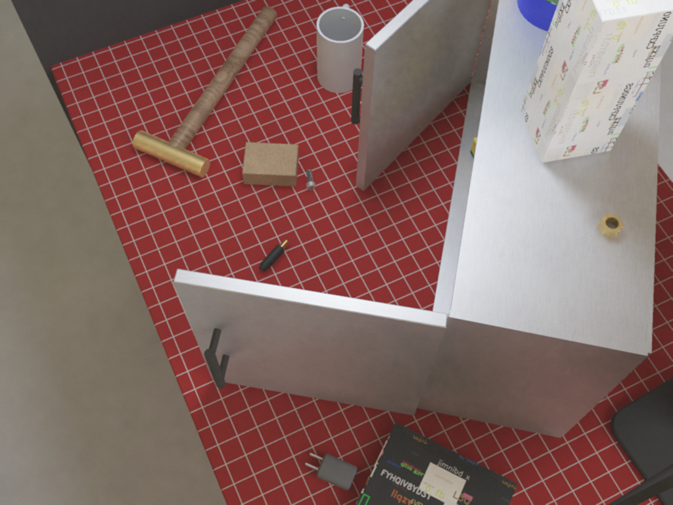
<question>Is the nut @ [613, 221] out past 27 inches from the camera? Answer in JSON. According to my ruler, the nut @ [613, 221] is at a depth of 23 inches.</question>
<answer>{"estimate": false}</answer>
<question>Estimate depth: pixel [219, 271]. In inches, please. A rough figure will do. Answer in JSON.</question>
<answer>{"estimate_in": 32}</answer>
